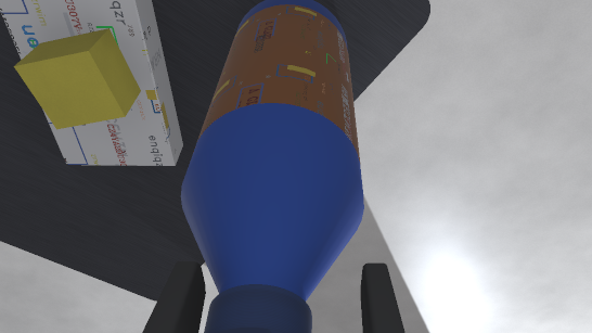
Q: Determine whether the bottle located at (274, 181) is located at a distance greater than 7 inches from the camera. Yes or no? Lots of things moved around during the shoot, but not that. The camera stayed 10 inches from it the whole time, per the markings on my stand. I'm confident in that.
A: yes
